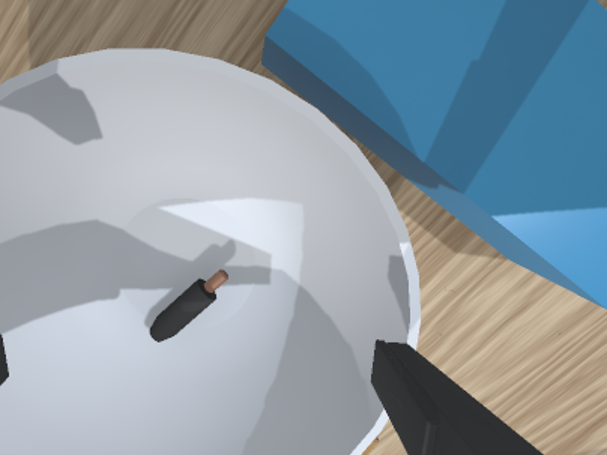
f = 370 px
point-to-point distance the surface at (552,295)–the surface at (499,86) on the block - 117mm
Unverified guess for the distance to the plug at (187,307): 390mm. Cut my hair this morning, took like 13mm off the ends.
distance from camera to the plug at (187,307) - 149mm
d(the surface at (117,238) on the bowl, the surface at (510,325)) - 183mm
